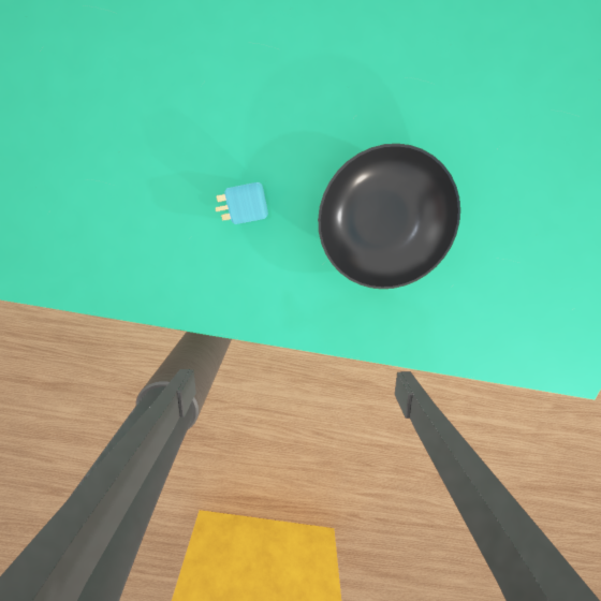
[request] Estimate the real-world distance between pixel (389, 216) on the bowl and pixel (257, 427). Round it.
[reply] 115 cm.
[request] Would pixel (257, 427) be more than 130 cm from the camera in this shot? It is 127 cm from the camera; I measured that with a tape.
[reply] No.
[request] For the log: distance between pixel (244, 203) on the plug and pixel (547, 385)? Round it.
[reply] 47 cm.
